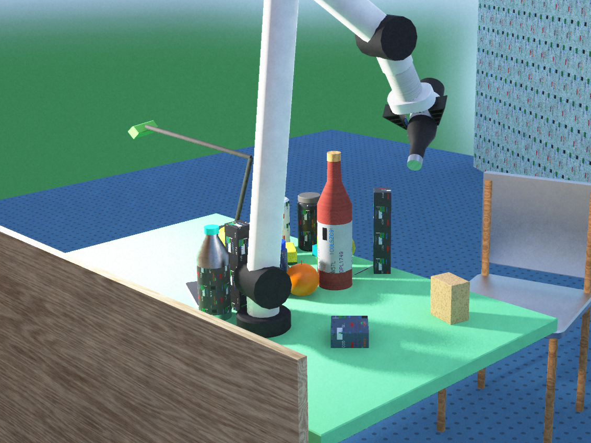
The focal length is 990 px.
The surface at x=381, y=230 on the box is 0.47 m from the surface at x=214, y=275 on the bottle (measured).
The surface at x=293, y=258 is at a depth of 2.46 m.
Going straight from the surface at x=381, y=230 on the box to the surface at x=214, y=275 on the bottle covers 0.47 m.
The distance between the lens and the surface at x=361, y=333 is 1.97 m.
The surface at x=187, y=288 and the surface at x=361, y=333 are 0.51 m apart.
